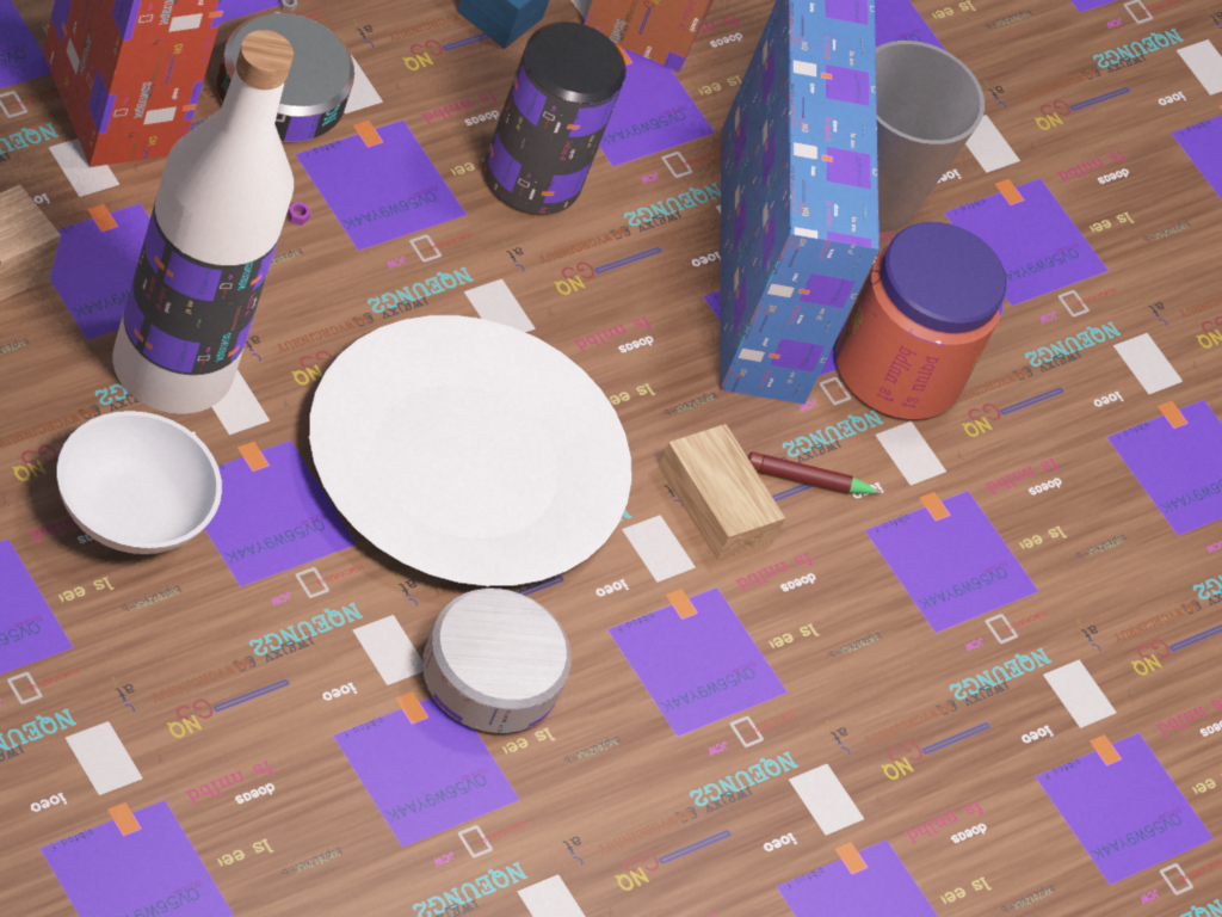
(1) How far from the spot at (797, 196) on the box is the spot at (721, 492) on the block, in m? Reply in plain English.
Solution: I get 0.19 metres.
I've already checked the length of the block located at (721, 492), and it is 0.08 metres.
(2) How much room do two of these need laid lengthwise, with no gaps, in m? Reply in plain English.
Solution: That comes to 0.16 metres.
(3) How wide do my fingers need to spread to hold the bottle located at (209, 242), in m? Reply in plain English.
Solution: 0.07 metres wide.
